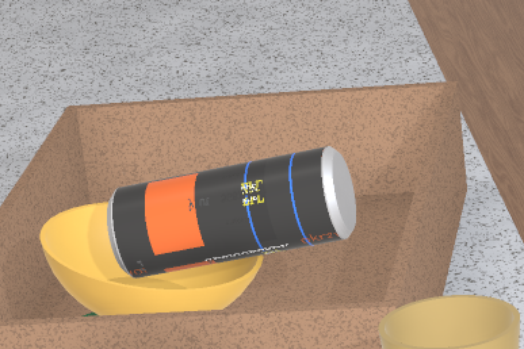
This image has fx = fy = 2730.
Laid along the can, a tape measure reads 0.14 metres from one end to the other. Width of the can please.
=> 0.05 metres wide.
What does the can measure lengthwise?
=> 0.14 metres end to end.
